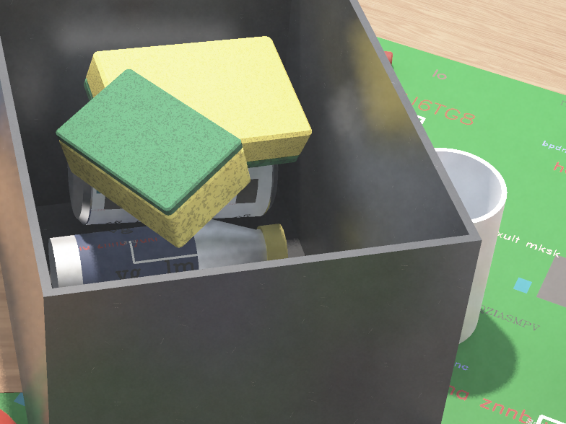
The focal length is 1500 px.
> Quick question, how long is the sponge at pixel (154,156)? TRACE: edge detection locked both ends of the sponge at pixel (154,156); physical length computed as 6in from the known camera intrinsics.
6in.
